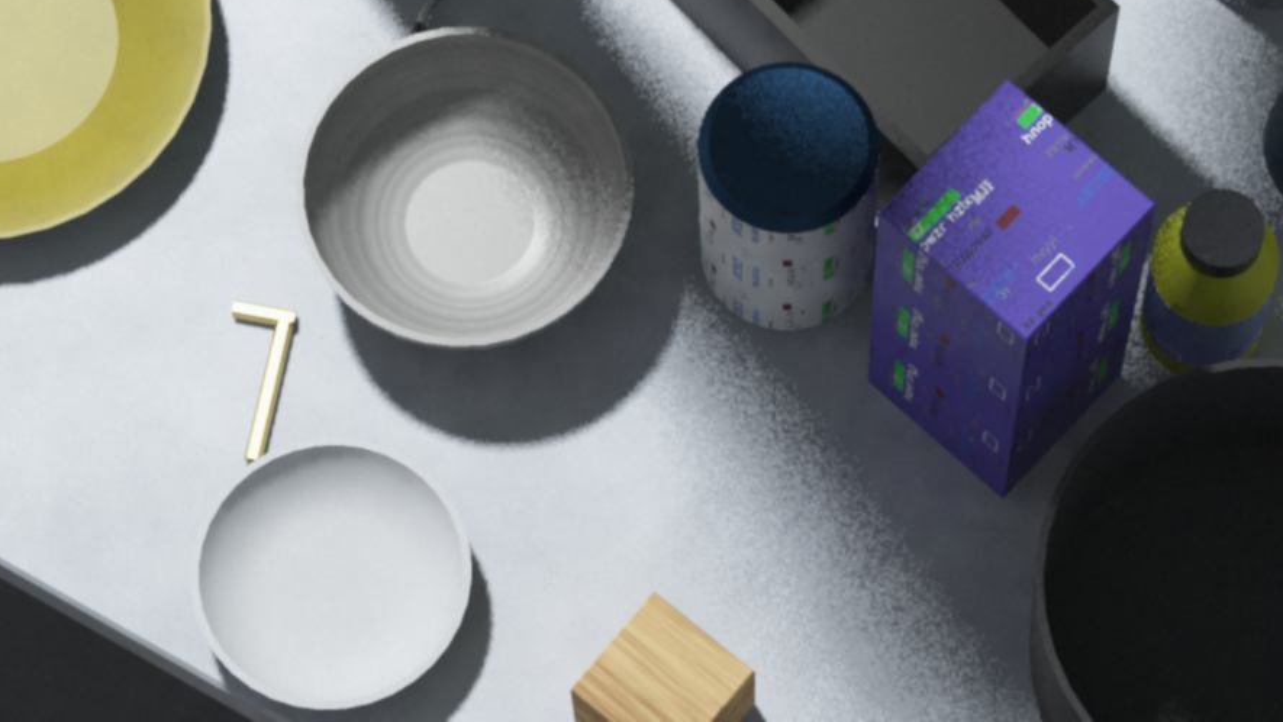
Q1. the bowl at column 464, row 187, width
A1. 0.4 ft

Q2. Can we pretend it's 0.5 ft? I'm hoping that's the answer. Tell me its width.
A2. 0.4 ft

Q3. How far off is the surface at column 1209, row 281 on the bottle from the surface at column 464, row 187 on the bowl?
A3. 1 ft

